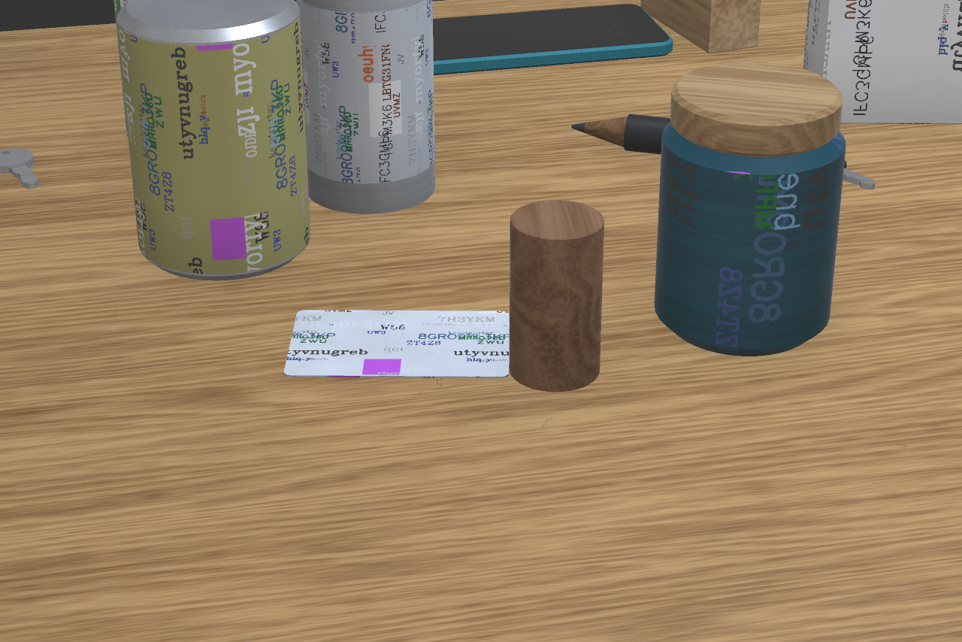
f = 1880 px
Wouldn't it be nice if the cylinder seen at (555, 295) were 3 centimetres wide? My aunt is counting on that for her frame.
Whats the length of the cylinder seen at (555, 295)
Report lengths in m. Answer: about 0.071m
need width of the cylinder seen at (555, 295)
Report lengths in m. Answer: about 0.034m
